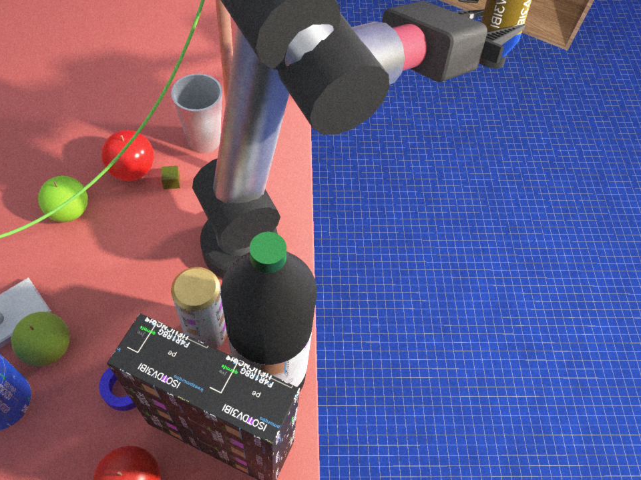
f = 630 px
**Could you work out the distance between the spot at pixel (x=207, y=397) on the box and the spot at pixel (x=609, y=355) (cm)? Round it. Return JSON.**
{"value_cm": 135}

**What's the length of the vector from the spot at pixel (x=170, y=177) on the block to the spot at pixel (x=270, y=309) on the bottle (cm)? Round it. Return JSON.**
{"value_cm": 41}

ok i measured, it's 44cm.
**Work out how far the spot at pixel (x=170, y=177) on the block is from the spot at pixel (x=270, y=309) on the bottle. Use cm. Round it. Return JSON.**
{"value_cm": 44}

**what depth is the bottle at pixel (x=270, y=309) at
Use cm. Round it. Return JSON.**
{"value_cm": 57}

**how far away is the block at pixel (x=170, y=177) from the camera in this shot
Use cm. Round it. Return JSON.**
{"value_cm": 94}

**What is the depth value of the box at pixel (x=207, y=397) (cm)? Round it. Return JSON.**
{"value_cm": 58}

